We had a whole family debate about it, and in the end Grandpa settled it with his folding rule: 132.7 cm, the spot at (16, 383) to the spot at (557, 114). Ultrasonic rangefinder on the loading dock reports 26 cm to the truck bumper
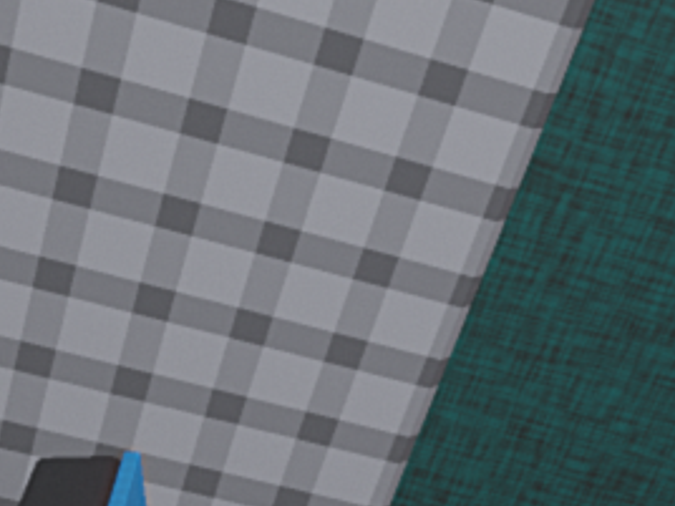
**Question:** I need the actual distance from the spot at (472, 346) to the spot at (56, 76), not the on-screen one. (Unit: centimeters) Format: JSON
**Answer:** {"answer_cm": 148}

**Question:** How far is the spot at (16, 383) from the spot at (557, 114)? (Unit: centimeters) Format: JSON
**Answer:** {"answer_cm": 132.7}

